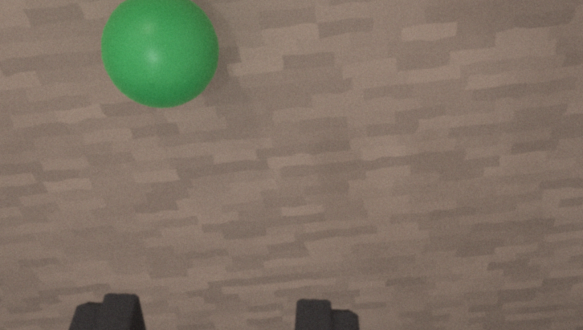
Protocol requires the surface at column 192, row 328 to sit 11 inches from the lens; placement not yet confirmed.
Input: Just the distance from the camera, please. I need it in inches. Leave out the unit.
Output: 18.4
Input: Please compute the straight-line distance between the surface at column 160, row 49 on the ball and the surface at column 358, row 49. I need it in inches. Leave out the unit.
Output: 4.5
